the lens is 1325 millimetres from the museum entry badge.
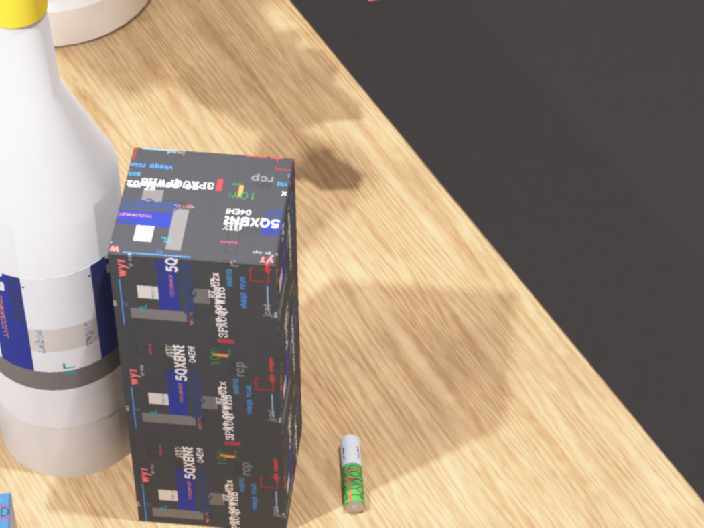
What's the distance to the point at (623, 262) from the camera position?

2325 millimetres

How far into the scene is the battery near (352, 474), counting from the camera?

1150 millimetres

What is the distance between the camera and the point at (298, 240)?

1281 millimetres

